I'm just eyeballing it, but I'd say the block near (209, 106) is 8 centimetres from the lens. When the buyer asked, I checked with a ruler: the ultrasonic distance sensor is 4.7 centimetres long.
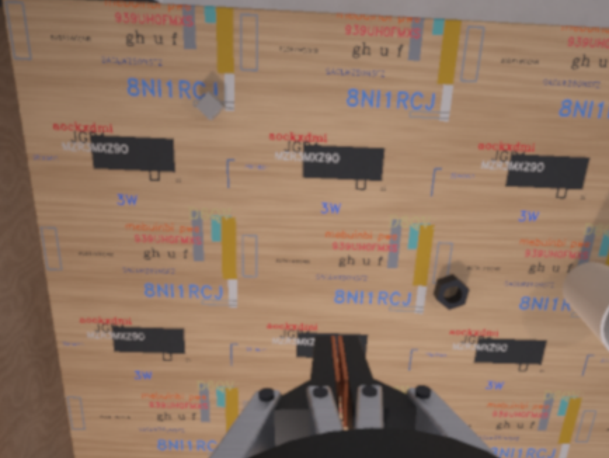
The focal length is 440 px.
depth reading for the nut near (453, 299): 48.1 centimetres
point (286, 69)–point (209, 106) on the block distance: 8.1 centimetres
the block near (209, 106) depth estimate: 42.2 centimetres
